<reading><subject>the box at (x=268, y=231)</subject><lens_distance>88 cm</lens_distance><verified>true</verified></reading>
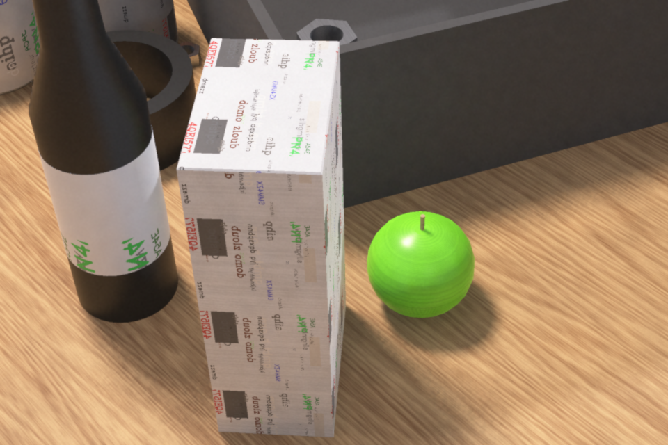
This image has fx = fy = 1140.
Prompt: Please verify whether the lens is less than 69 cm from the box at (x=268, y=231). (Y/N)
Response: N

